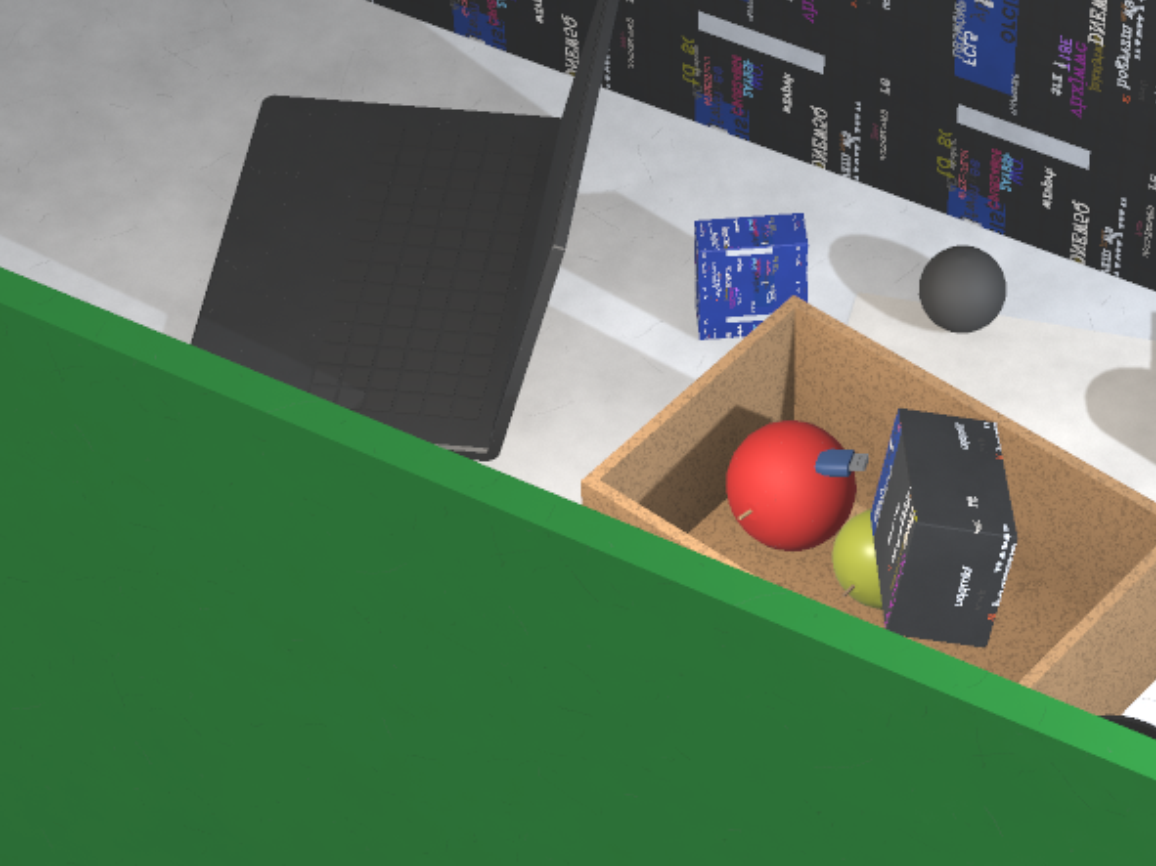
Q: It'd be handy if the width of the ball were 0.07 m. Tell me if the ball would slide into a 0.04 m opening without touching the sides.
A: no
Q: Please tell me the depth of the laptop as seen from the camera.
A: 2.64 m
